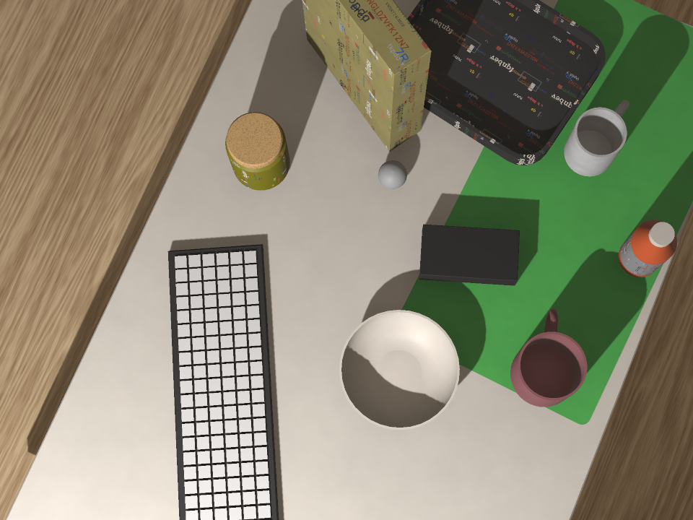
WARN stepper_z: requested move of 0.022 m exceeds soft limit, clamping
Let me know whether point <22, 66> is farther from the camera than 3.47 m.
no

